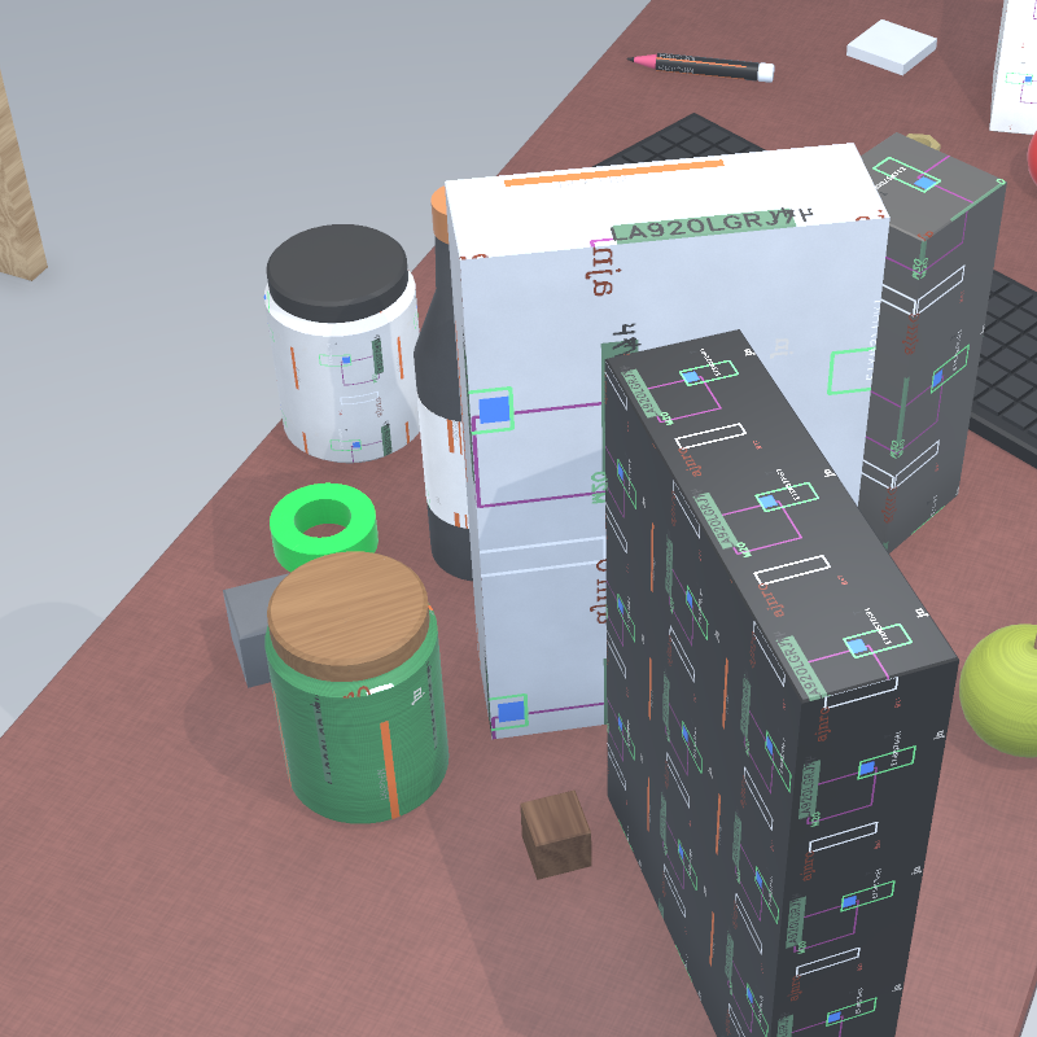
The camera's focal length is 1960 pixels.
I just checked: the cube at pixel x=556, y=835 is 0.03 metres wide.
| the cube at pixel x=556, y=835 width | 0.03 metres |
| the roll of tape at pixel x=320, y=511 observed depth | 1.075 metres |
